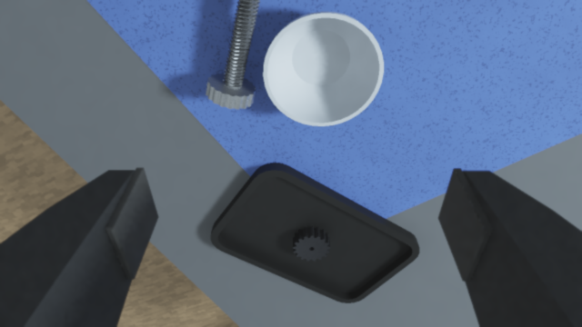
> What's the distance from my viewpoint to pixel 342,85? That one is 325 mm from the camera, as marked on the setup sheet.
325 mm.
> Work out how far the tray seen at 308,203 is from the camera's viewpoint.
~409 mm.
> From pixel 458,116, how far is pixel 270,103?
~167 mm.
